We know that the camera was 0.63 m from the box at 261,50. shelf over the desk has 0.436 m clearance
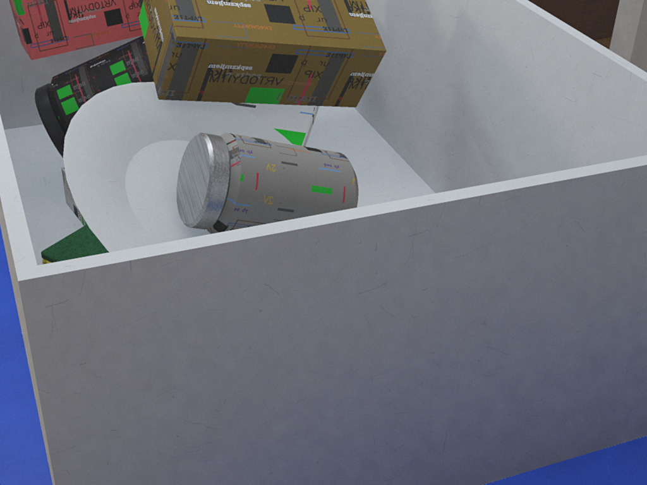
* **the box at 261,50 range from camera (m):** 0.63
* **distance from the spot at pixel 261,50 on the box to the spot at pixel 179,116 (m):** 0.075
